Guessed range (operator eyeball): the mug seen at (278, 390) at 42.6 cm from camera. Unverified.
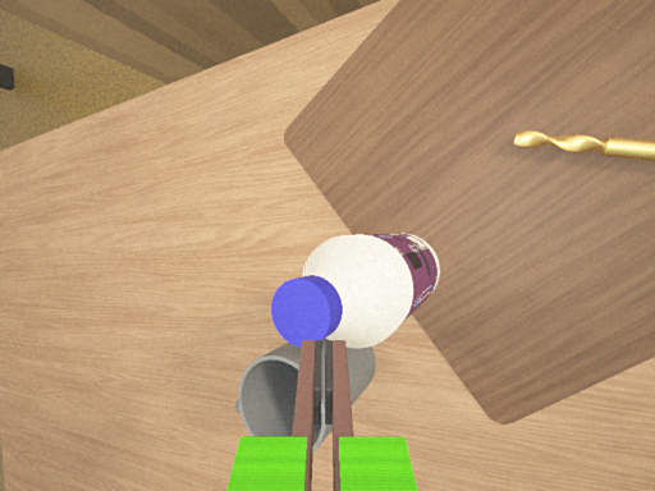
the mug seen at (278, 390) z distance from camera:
30.6 cm.
